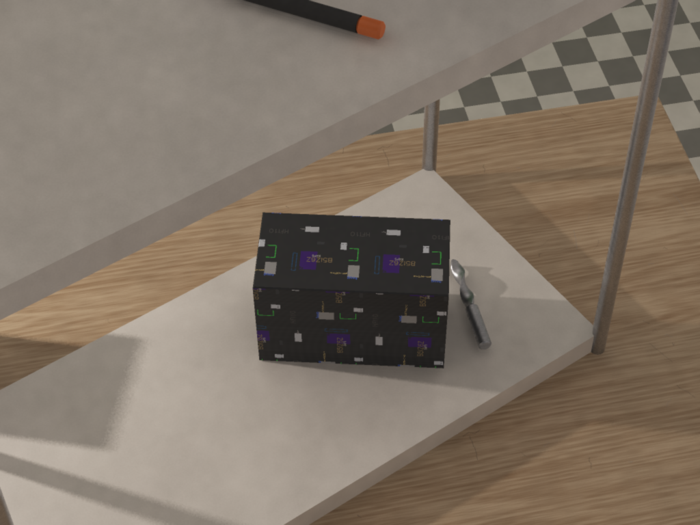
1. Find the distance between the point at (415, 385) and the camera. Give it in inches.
36.8 inches
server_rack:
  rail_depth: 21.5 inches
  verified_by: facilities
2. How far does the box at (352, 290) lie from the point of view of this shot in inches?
34.9 inches
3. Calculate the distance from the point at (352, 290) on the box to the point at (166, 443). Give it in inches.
6 inches
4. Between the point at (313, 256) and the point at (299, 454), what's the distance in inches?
4.9 inches
